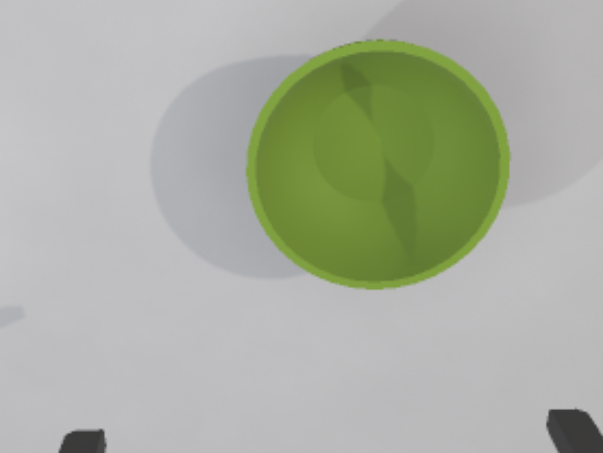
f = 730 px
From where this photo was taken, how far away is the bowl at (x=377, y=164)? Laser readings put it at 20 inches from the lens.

20 inches

